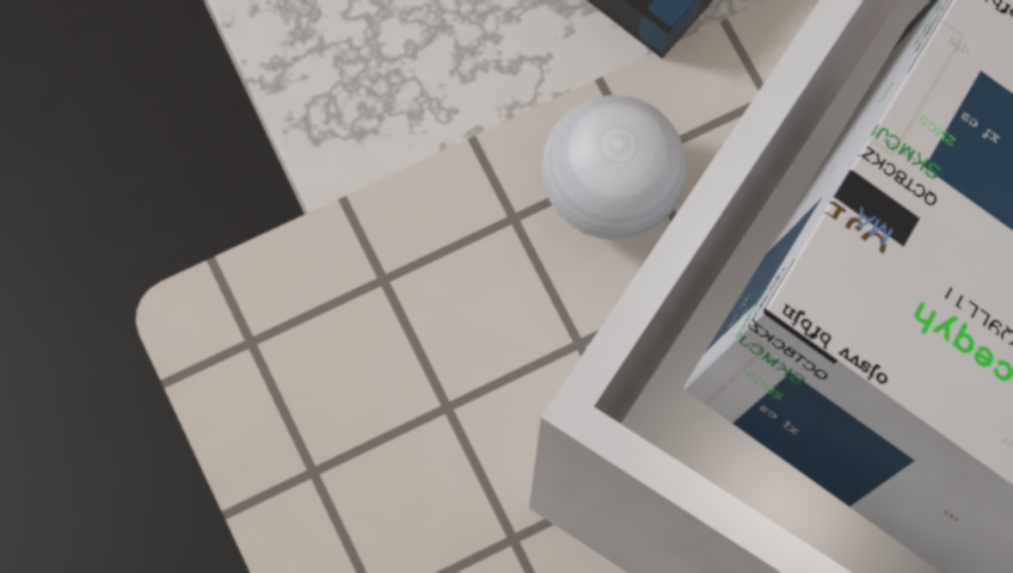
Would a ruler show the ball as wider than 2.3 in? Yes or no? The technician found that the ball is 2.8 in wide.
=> yes
